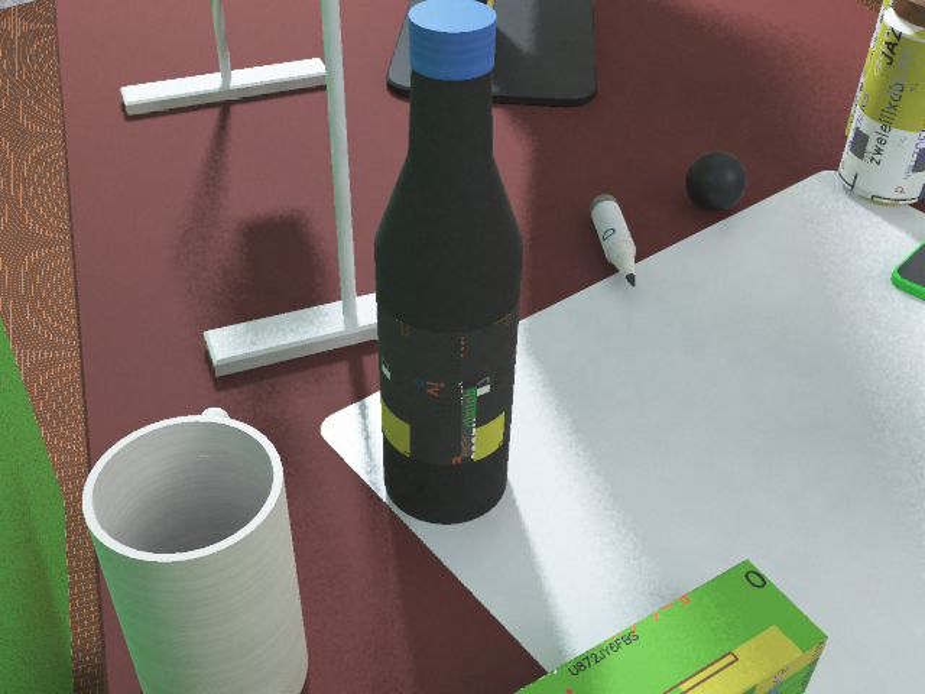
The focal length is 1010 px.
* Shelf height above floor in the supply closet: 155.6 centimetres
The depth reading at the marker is 62.8 centimetres.
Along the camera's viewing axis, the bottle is 38.3 centimetres out.
